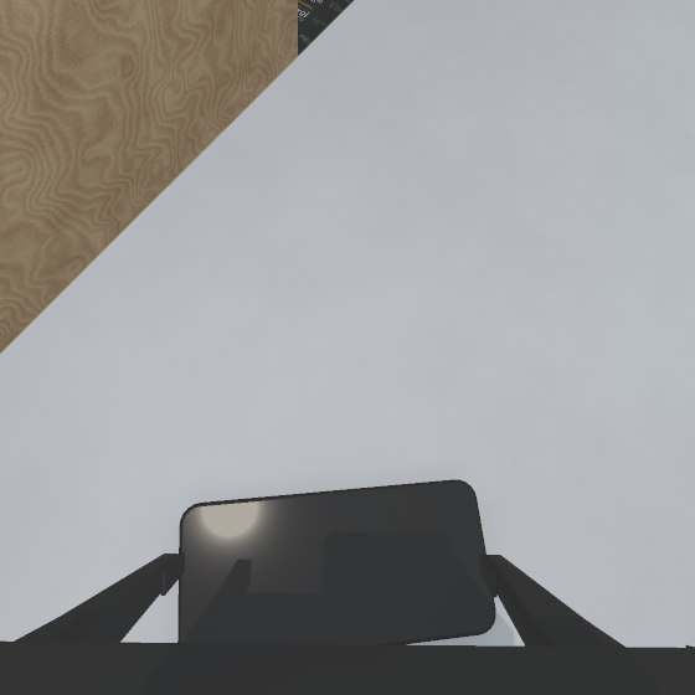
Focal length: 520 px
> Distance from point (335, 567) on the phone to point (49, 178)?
608 millimeters.
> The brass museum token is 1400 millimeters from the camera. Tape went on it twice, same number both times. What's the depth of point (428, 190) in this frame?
332 millimeters.
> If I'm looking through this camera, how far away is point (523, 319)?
307 millimeters.
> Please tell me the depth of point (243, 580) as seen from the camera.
238 millimeters.
